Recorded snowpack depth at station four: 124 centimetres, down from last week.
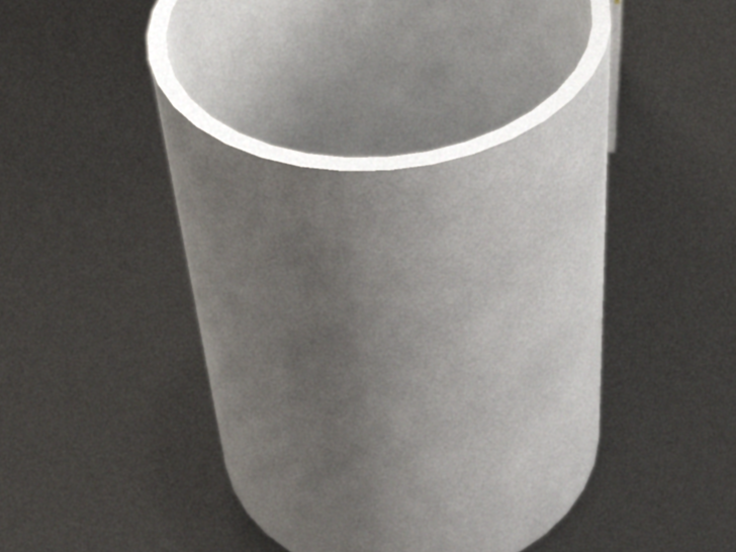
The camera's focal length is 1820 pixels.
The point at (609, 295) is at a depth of 40 centimetres.
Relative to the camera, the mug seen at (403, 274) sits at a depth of 30 centimetres.
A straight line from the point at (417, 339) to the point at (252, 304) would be 3 centimetres long.
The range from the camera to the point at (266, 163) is 28 centimetres.
